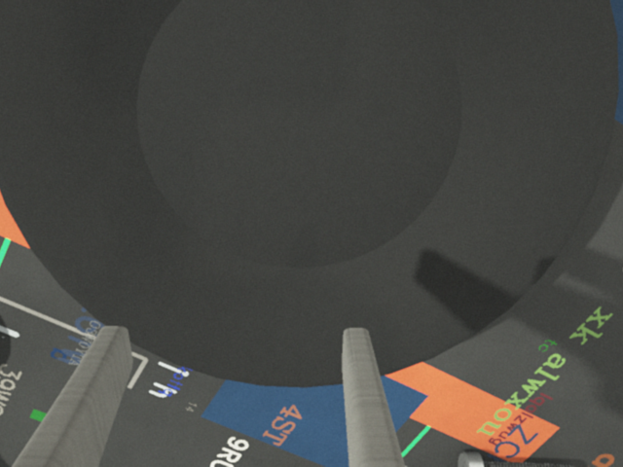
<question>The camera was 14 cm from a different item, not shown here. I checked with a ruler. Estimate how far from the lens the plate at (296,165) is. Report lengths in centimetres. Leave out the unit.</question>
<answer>21</answer>
